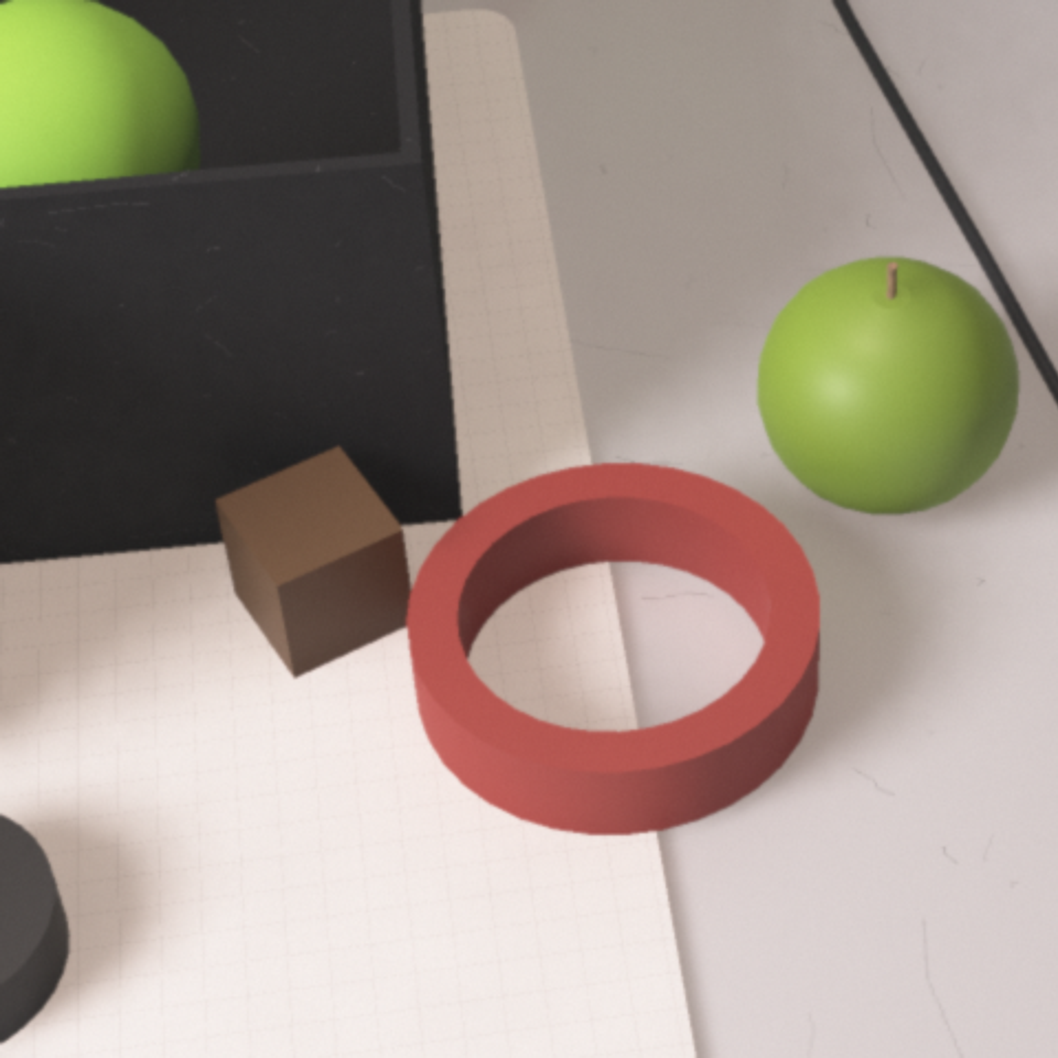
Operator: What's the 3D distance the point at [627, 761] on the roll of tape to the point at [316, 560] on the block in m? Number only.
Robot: 0.094
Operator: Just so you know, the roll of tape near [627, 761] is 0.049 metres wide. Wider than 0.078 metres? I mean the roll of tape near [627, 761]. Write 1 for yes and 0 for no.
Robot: 0
